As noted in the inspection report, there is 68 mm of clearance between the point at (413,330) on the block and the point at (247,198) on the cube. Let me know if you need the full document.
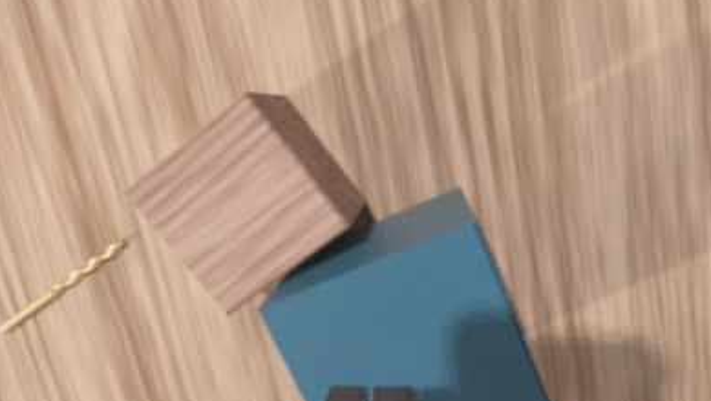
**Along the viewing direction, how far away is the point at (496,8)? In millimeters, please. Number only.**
211

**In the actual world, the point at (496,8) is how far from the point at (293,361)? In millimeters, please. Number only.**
150

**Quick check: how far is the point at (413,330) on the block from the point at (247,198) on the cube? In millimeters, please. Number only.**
68

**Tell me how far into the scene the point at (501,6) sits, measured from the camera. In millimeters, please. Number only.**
210

